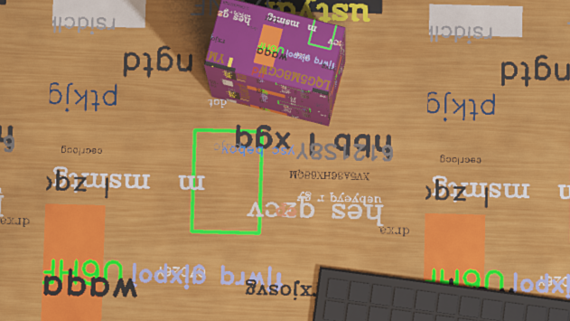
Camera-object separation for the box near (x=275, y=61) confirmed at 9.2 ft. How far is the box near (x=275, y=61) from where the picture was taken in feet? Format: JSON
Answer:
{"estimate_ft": 9.2}
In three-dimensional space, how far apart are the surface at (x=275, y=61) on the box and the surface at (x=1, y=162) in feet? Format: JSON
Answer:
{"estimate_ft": 1}
